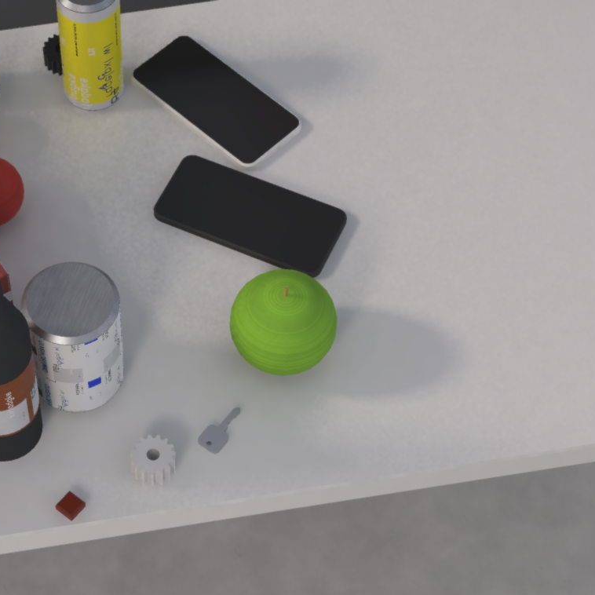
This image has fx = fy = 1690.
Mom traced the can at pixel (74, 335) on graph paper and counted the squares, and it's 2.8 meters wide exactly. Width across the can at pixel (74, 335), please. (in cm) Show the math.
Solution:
2.8 meters can't be right, so I'll go by the picture.
Distance ≈ 125.7 cm
Edge pixels: (31, 345), (121, 327)
Size in the image = √((121 − 31)² + (345 − 327)²) = 92 px
Physical size = distance × size in the image / focal length = 125.7 × 92 / 1690 = 6.8 cm
